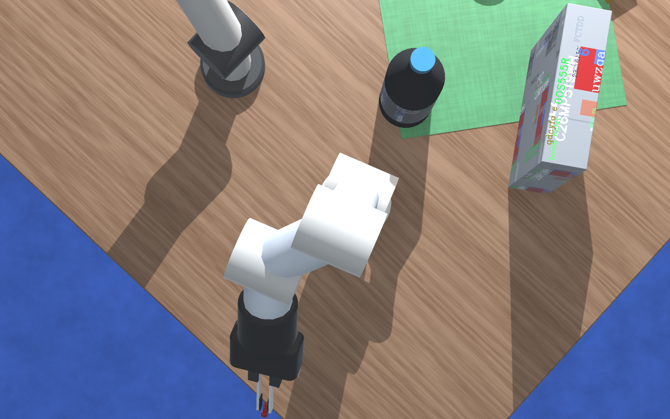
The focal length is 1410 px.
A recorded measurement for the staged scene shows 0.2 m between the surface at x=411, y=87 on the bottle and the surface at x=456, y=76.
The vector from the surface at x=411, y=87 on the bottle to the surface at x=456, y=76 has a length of 0.2 m.
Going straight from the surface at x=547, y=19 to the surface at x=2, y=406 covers 1.13 m.
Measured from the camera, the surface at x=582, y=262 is 1.62 m away.
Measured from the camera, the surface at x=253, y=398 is 2.27 m away.
